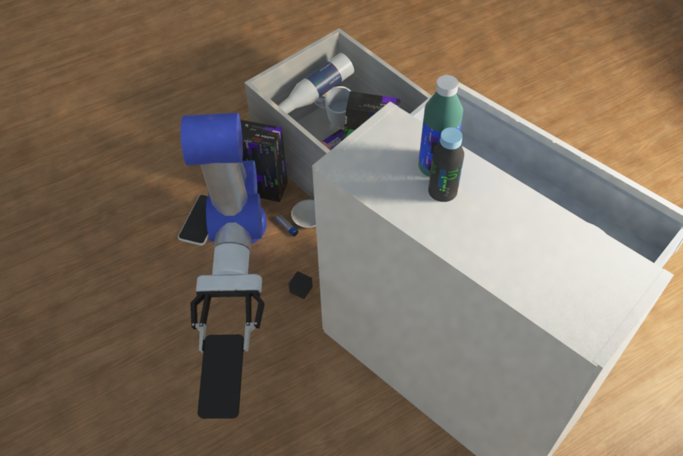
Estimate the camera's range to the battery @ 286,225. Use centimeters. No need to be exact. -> 175 cm.
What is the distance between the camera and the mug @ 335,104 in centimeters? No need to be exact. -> 191 cm.
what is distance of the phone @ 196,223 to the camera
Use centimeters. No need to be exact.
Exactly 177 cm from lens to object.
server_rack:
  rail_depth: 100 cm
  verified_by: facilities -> 177 cm.
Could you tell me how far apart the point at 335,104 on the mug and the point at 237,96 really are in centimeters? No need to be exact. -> 30 cm.
